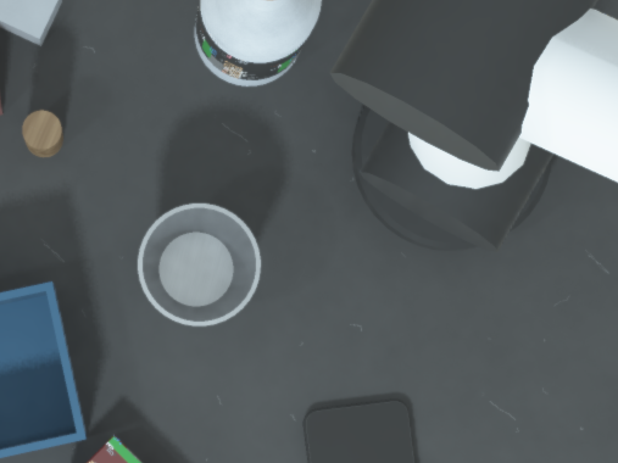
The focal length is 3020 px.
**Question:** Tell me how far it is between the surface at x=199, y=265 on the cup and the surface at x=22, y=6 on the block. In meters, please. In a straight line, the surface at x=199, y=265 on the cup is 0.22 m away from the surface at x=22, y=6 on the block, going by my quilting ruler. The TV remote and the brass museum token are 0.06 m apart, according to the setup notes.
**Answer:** 0.22 m

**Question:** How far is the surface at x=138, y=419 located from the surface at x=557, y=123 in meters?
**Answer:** 0.59 m

